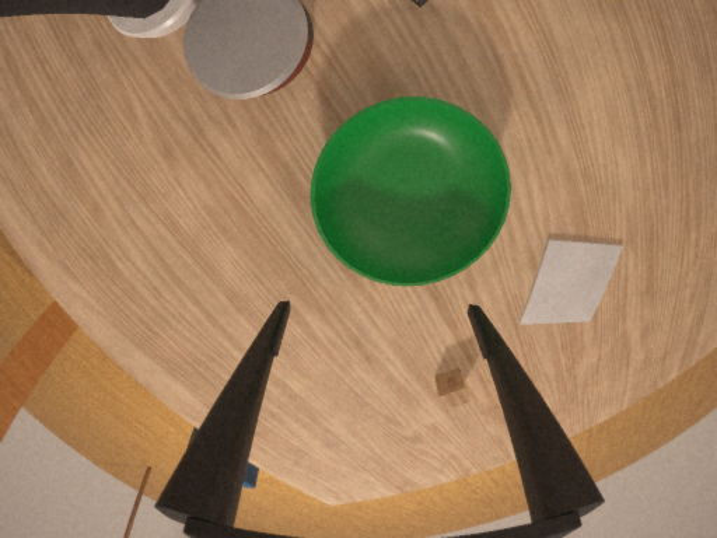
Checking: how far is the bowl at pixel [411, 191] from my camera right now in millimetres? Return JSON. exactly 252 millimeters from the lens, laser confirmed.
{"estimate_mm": 252}

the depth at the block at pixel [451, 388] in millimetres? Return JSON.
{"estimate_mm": 348}

